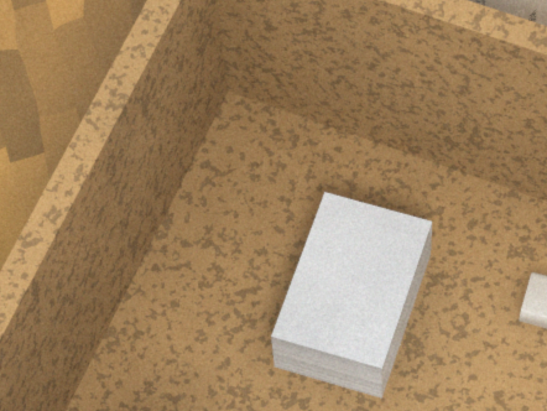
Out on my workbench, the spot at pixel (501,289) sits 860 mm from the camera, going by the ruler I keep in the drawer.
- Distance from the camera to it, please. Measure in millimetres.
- 860 mm
